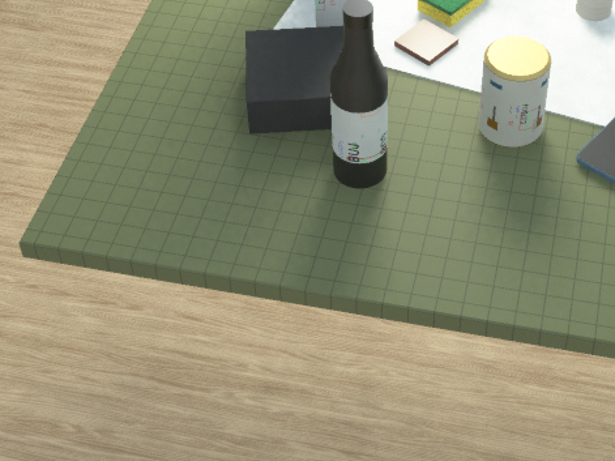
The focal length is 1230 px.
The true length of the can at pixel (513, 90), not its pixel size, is 0.12 m.
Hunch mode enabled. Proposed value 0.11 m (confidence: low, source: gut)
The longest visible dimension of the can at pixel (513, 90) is 0.12 m.
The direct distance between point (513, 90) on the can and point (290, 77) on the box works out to 0.26 m.
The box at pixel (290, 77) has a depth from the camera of 1.4 m.
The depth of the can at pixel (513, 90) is 1.33 m.
